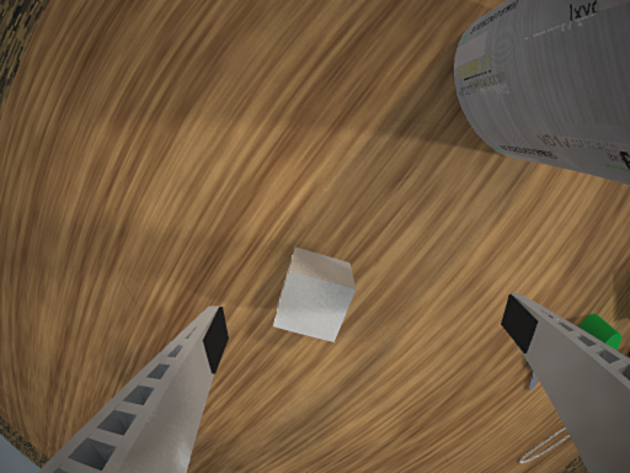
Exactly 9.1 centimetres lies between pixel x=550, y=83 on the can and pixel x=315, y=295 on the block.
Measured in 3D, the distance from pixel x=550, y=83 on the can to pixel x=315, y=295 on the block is 9.1 centimetres.
